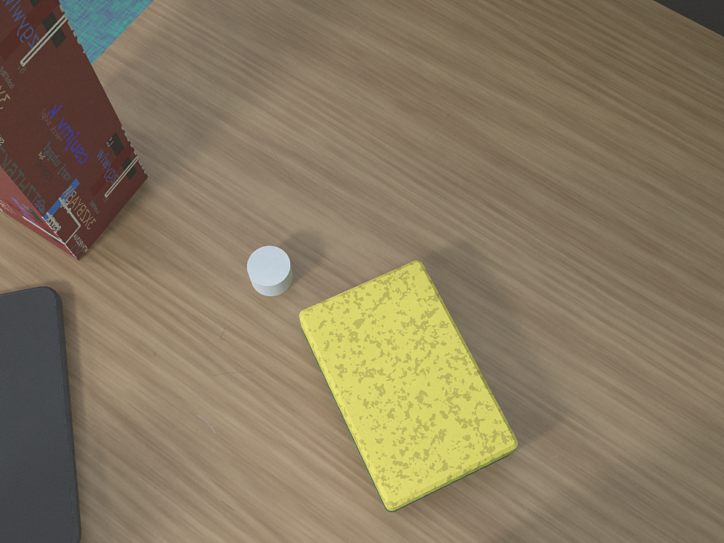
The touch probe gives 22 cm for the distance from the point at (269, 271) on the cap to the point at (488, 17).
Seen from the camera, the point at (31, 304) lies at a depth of 46.5 cm.
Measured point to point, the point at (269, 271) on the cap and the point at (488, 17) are 22 cm apart.
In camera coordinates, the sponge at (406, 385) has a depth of 43 cm.
